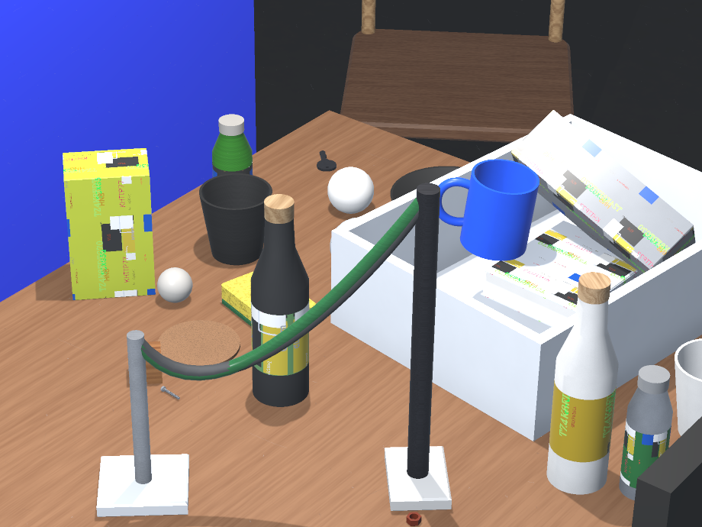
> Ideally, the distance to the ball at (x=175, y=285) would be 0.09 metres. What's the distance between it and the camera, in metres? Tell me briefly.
The ball at (x=175, y=285) has a depth from the camera of 2.16 metres.
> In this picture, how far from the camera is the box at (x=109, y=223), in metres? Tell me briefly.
The range from the camera to the box at (x=109, y=223) is 2.14 metres.
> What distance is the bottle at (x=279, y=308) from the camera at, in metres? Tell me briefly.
The z-distance from the camera to the bottle at (x=279, y=308) is 1.96 metres.
